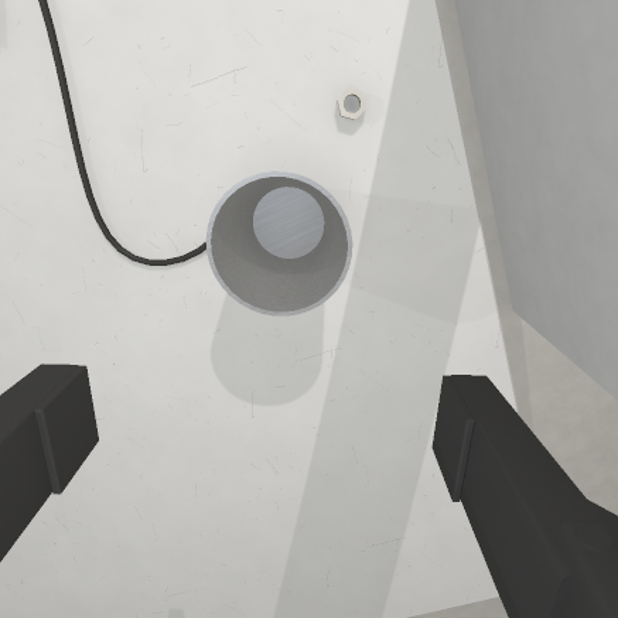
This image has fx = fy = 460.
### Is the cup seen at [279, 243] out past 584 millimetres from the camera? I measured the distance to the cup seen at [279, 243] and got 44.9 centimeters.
no

